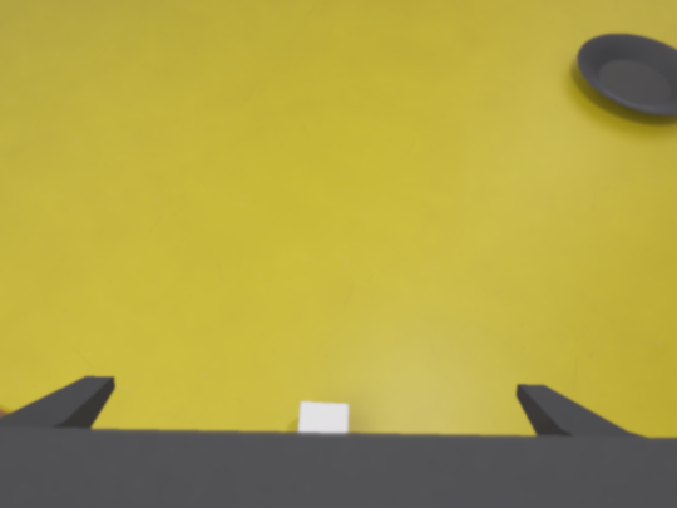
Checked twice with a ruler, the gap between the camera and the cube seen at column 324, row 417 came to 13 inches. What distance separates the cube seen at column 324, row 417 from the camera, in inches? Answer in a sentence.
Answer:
That's given as 13 inches.
